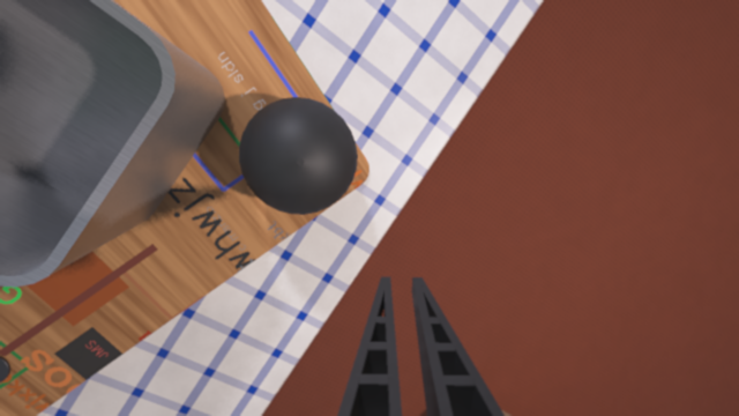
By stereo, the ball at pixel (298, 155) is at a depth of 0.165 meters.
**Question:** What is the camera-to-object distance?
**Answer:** 0.165 meters

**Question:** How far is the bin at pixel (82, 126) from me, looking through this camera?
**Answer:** About 0.199 meters

